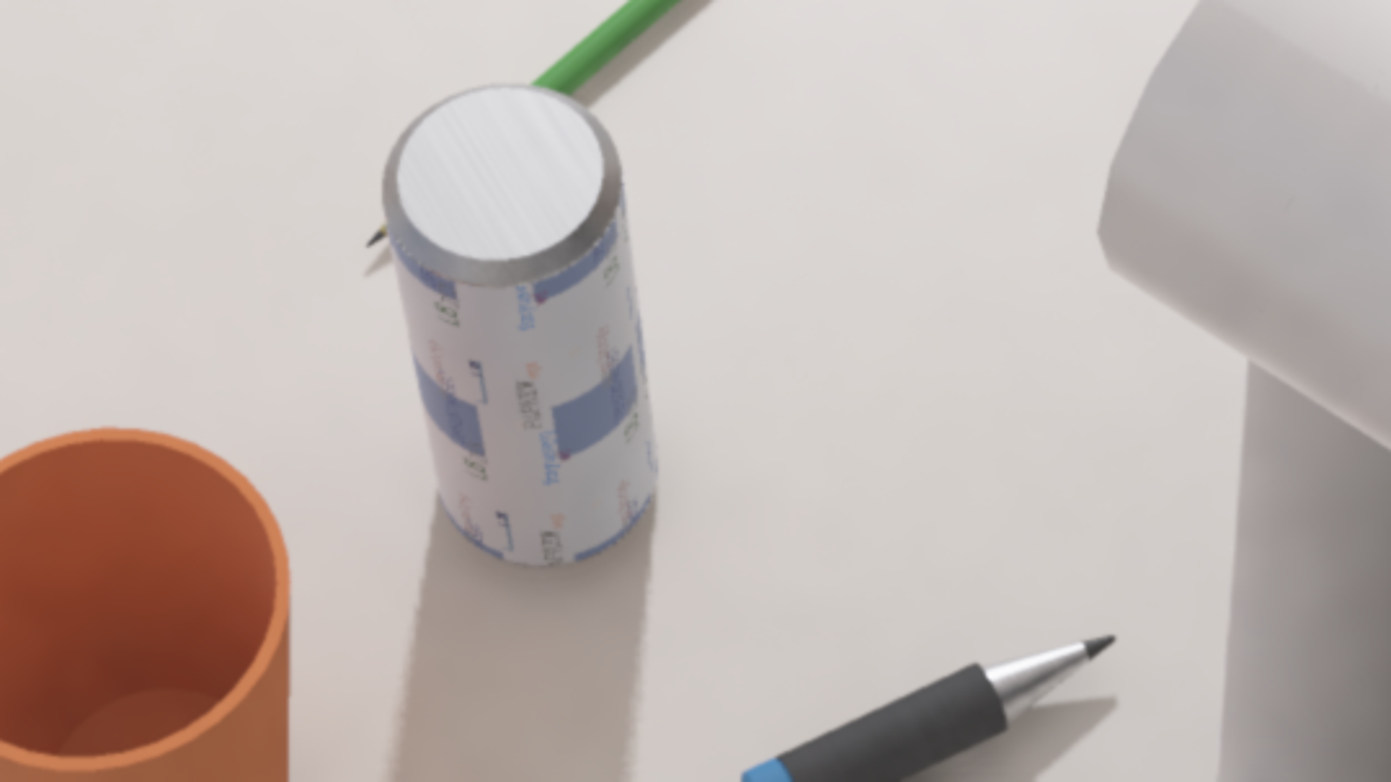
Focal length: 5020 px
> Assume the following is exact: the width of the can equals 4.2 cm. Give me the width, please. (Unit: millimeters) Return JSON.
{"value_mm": 42}
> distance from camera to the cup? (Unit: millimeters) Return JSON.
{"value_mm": 930}
